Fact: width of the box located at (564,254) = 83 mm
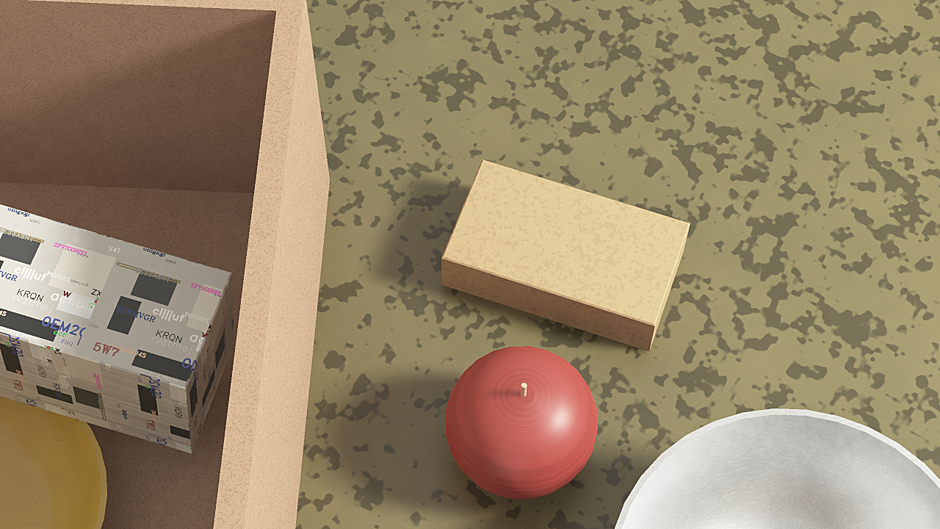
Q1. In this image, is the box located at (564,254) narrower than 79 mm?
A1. no

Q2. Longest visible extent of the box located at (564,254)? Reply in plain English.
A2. The overall length of the box located at (564,254) works out to 138 mm.

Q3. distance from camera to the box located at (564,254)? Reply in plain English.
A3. The camera is separated from the box located at (564,254) by 1081 mm.

